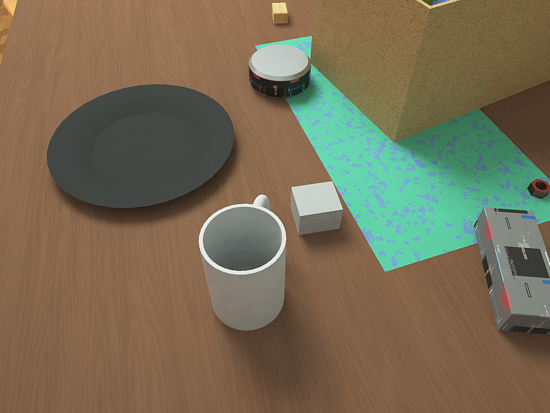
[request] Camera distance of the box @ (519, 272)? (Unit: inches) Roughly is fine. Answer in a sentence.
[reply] It's about 16 inches away.
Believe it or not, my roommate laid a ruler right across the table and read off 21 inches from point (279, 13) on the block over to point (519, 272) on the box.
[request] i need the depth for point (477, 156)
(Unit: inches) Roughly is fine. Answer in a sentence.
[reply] It's 21 inches away.
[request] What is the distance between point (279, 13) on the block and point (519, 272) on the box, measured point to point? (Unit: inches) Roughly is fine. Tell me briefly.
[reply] 21 inches, going by the figure you gave.
